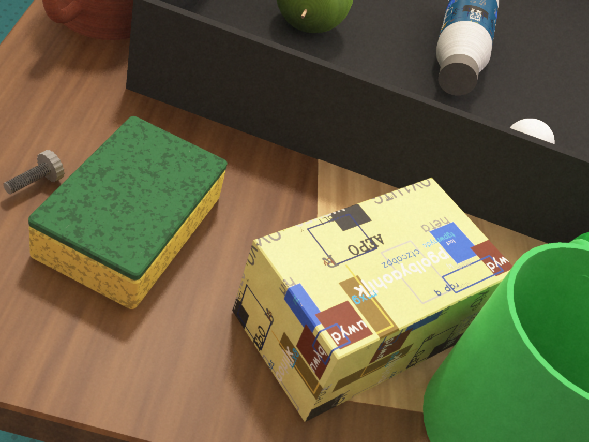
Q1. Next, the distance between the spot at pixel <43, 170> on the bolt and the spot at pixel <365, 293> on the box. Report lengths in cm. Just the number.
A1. 21

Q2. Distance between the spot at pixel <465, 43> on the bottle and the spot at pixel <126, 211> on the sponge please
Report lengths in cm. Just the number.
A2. 32

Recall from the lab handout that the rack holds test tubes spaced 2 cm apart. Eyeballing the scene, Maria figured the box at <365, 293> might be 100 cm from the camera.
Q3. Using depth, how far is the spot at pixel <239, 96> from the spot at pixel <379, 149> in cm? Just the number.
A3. 10.2

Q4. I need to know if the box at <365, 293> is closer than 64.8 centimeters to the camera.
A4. yes

